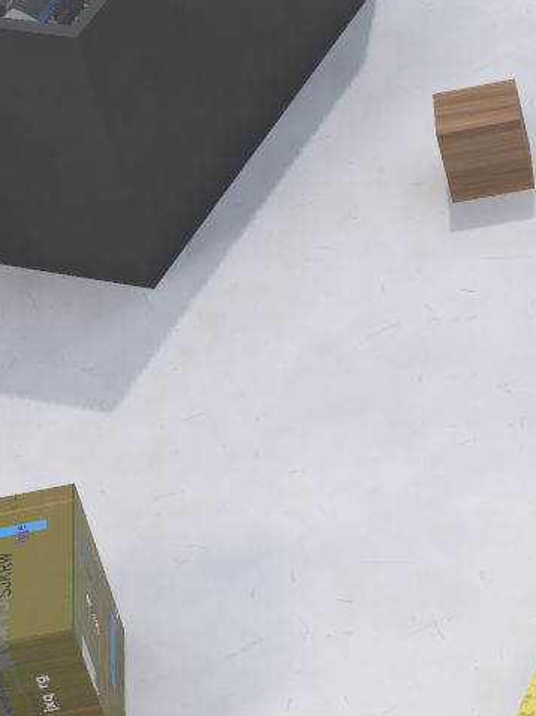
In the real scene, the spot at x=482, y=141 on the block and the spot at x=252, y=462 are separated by 16cm, point to point.
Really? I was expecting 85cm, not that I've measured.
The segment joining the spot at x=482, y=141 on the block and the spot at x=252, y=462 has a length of 16cm.
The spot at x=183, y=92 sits 151cm from the camera.
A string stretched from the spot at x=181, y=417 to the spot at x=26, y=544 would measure 16cm.
